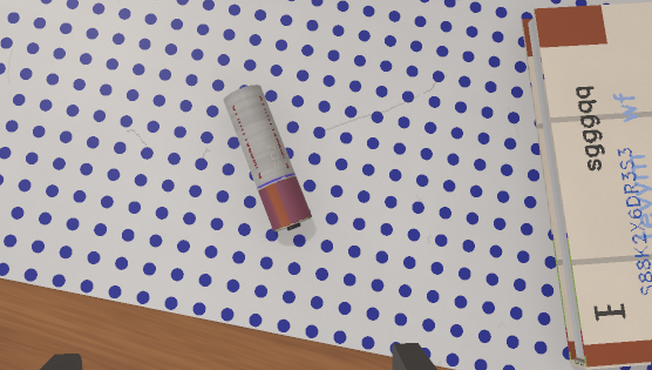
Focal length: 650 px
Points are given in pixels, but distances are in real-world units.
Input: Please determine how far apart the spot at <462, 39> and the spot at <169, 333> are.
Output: Roughly 15.1 centimeters
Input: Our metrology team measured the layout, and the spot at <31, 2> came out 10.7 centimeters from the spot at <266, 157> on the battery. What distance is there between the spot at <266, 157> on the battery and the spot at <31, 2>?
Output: 10.7 centimeters
